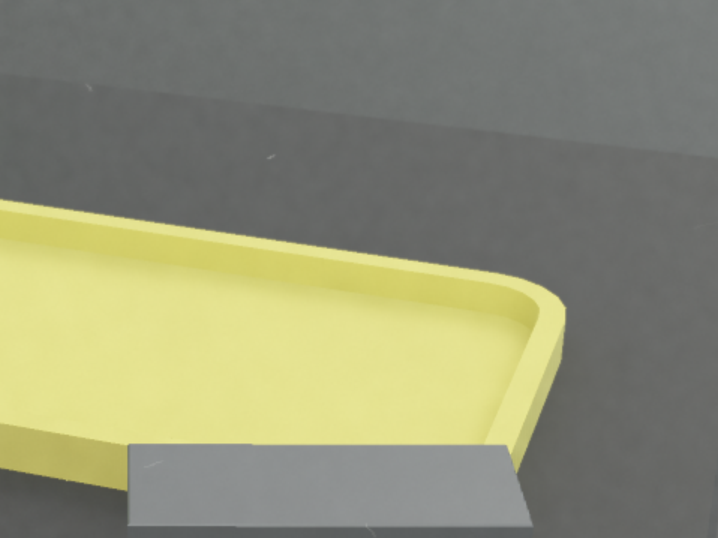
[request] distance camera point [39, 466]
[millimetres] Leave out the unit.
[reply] 473
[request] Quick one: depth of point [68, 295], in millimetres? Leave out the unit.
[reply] 554
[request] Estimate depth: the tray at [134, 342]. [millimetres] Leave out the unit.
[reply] 531
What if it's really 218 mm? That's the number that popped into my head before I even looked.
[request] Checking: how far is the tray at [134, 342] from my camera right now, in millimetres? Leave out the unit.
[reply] 531
